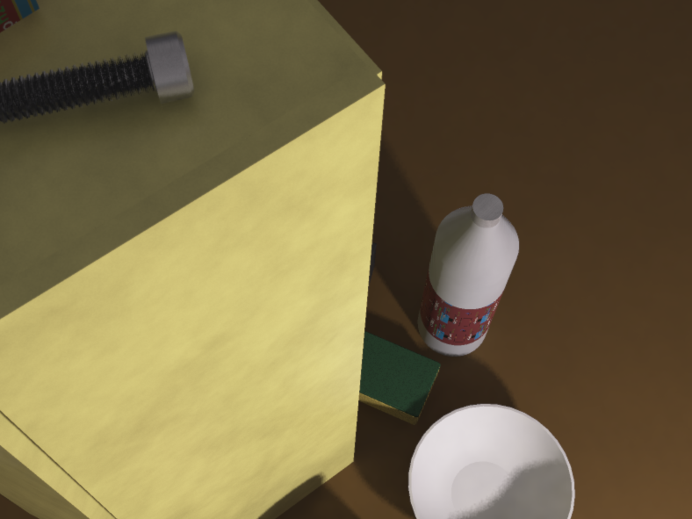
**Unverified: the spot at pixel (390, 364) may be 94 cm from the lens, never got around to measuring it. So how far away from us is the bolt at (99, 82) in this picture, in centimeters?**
Around 44 cm.

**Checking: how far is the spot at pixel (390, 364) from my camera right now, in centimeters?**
Around 117 cm.

